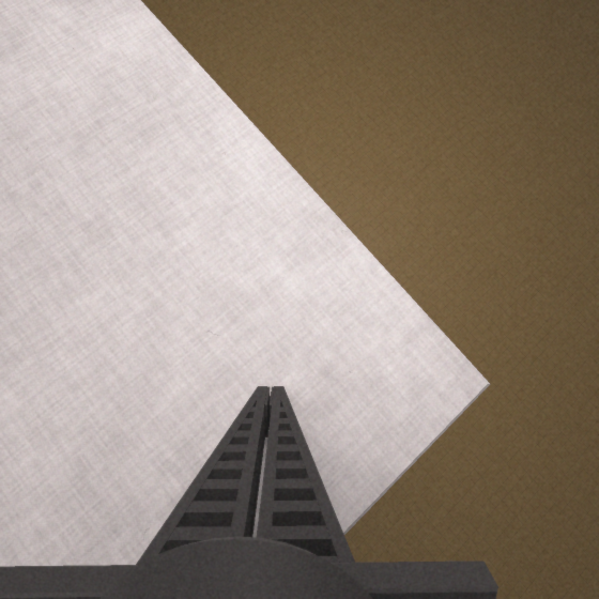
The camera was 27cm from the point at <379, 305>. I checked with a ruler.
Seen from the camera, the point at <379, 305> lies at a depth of 27cm.
